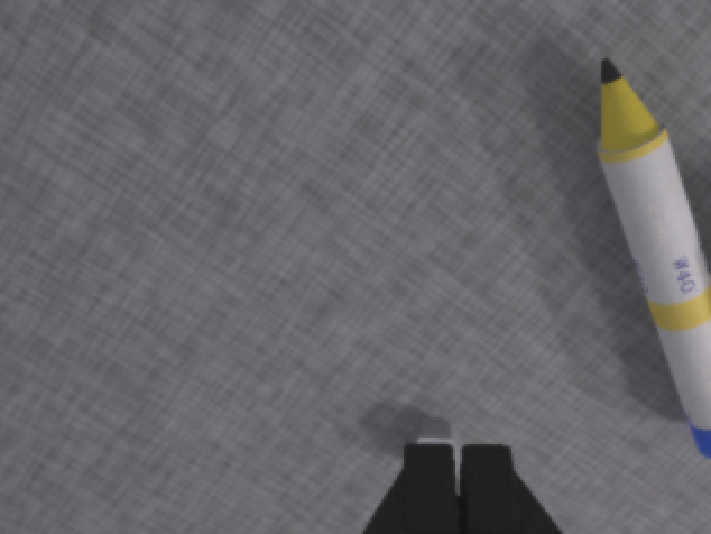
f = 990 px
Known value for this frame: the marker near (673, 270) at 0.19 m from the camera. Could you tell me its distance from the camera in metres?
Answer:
0.19 m from the camera.
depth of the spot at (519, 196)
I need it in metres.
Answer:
0.199 m.
